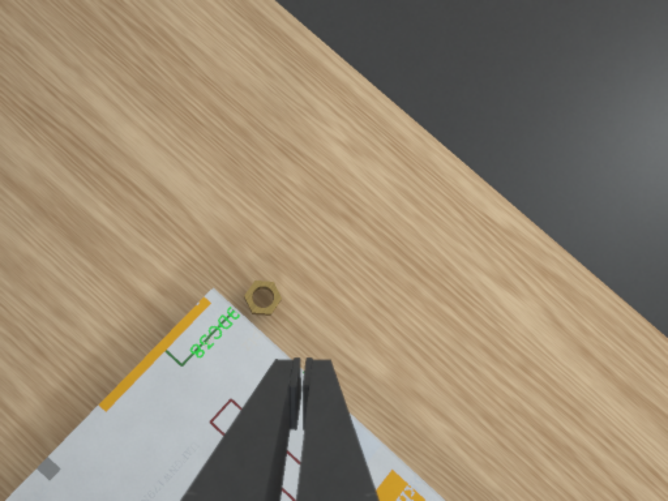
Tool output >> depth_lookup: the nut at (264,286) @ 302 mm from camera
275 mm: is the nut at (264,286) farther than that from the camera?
yes
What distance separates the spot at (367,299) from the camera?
Depth: 317 mm.
